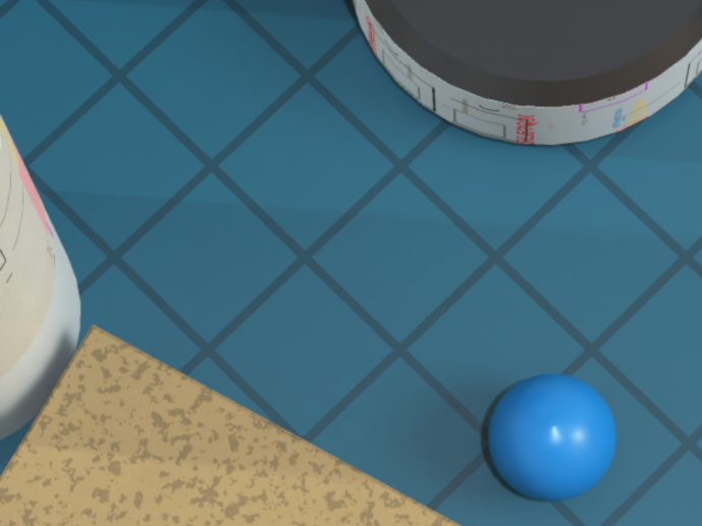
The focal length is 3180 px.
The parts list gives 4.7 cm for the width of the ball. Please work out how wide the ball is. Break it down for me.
Actual span = 4.7 cm (given)
Answer: 4.7 cm
